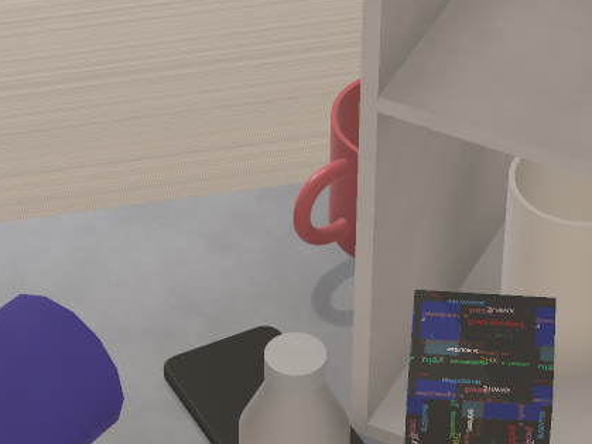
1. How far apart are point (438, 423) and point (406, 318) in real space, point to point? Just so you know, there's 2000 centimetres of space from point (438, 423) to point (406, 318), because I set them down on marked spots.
That 2000 centimetres doesn't fit this picture. I'd estimate 24 centimetres.
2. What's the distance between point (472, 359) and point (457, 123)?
Roughly 13 centimetres in a straight line.
